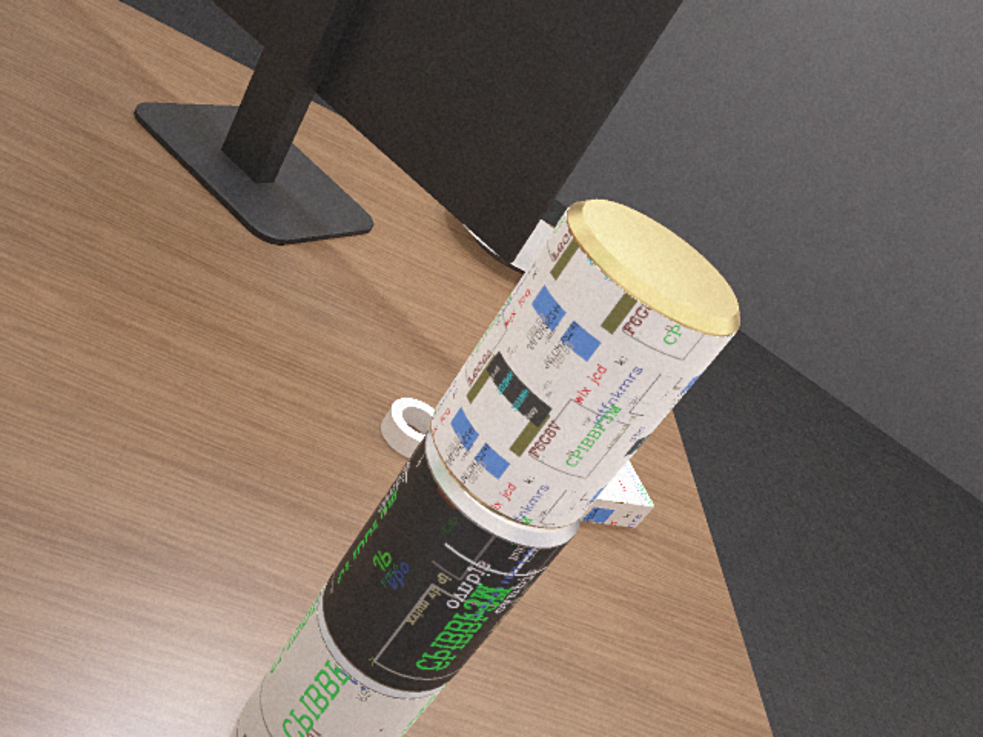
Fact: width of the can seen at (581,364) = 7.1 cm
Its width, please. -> 7.1 cm
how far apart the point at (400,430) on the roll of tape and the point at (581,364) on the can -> 41.4 cm
